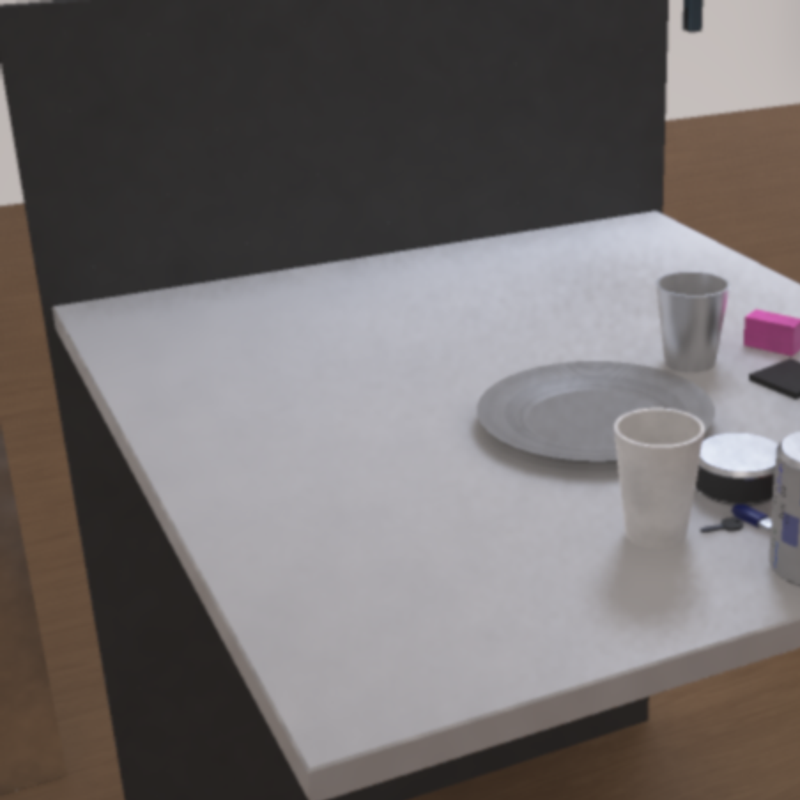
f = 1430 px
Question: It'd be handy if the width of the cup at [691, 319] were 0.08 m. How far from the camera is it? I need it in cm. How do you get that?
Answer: True span ~ 6.6 cm
Endpoints: (661, 322), (723, 322)
Span in pixels = 723 - 661 = 62 px
Distance = focal length * true span / span in pixels = 1430 * 6.6 / 62 = 152.2 cm
